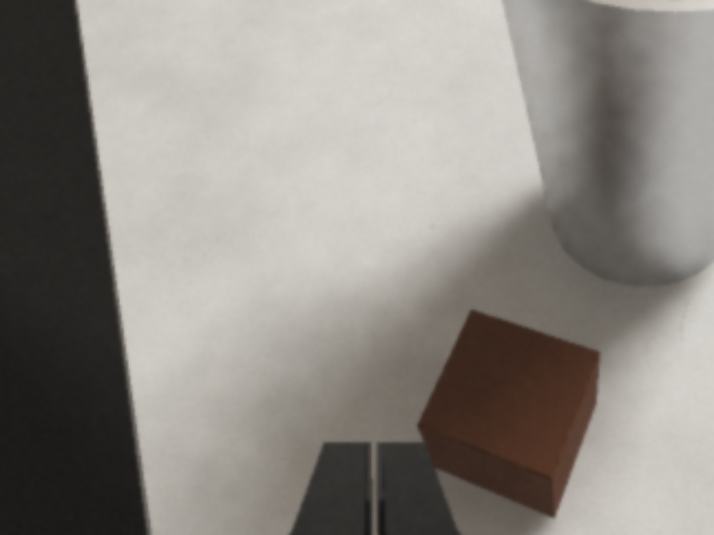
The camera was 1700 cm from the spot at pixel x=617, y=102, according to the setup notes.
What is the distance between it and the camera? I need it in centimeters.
1700 cm can't be right. It looks like about 14.8 cm.
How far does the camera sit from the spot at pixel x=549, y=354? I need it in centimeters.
Roughly 17.8 cm.
